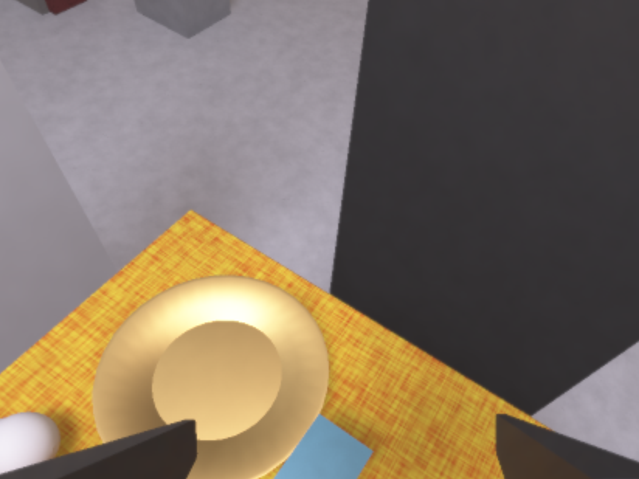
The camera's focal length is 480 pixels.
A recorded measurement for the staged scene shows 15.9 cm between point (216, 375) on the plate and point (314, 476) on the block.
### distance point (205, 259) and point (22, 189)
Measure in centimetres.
40.2

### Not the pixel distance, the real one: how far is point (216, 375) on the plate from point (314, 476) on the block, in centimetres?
15.9

